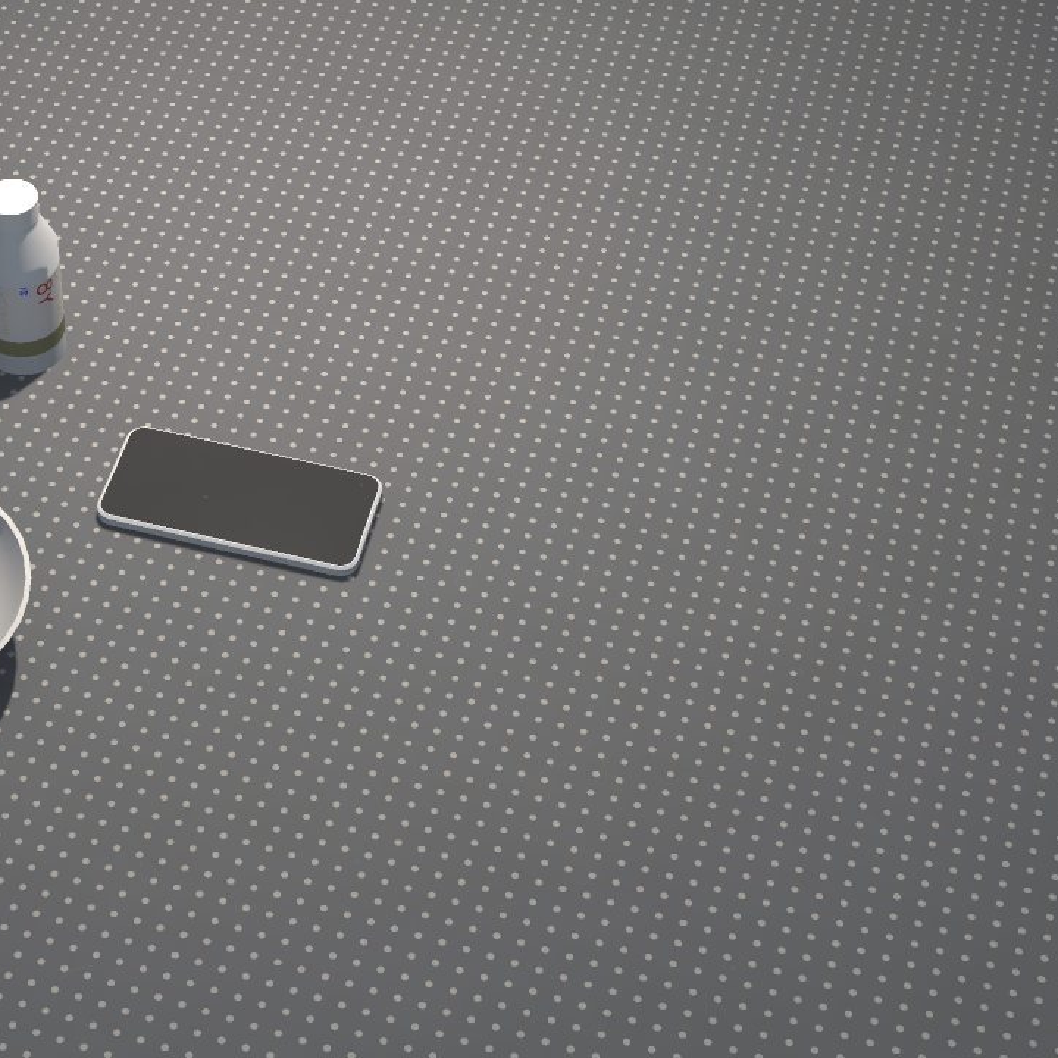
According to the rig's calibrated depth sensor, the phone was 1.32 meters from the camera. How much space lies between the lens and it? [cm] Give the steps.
Depth = 132.0 cm (your figure)
So the depth is 132.0 cm.
